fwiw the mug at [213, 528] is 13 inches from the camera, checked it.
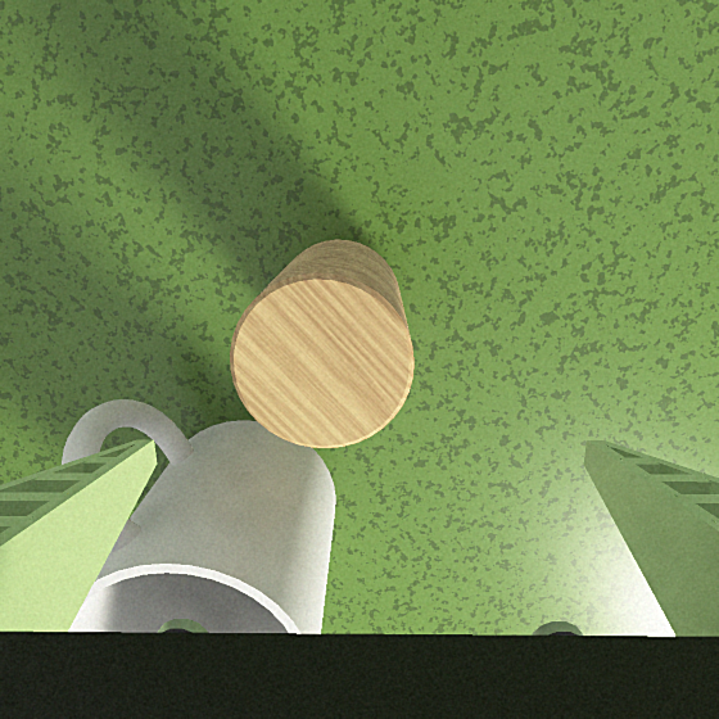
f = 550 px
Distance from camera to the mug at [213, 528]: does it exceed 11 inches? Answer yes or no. yes
